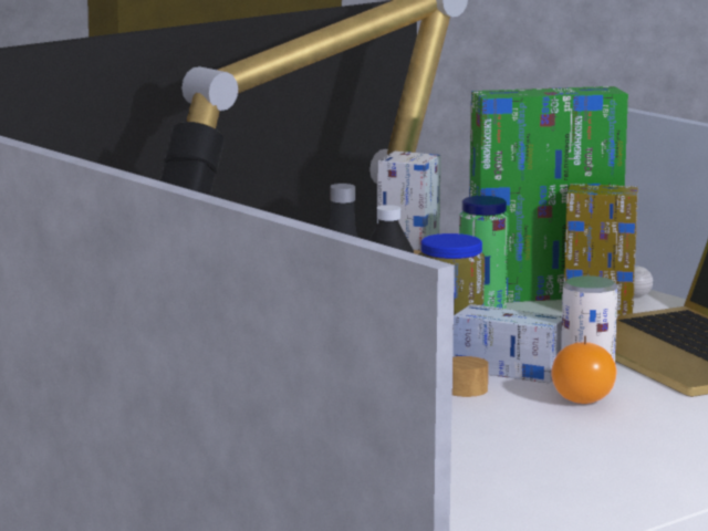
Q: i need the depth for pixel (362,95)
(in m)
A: 3.47m.
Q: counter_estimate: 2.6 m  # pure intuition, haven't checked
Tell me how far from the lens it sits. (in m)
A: 3.47m.
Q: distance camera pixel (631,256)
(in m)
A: 3.07m.
